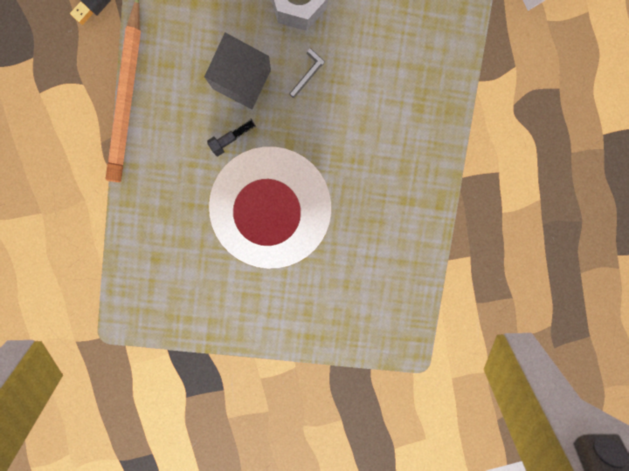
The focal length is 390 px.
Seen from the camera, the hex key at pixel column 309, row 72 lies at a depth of 29.7cm.
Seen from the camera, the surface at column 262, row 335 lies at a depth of 32.3cm.
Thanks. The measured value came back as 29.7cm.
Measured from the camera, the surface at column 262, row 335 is 29.7cm away.
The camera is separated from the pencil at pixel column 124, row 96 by 26.2cm.
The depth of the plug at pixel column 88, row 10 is 25.5cm.
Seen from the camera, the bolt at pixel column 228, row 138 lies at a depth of 27cm.
